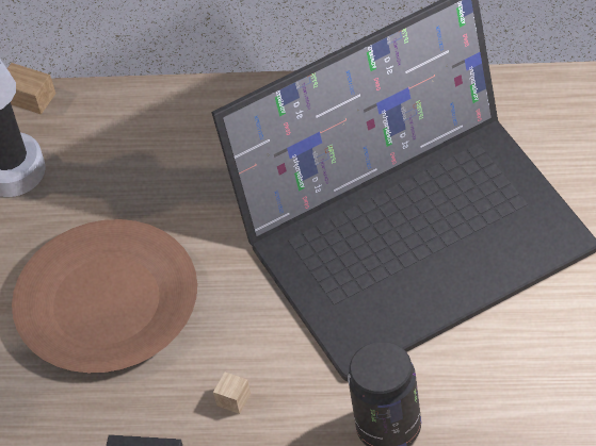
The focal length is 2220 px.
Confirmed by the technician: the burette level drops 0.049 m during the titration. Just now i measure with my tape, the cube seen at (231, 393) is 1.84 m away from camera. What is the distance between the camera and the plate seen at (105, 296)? 1.94 m.
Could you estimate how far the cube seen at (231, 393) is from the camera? 1.84 m.
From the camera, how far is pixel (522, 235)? 1.92 m.
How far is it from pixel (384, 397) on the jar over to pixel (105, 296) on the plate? 0.31 m.
